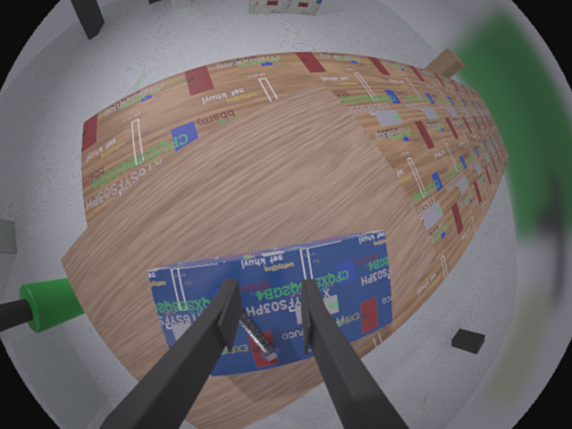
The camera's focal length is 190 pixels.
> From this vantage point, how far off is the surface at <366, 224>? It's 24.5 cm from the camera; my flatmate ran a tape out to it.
24.5 cm
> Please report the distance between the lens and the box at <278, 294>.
13.4 cm
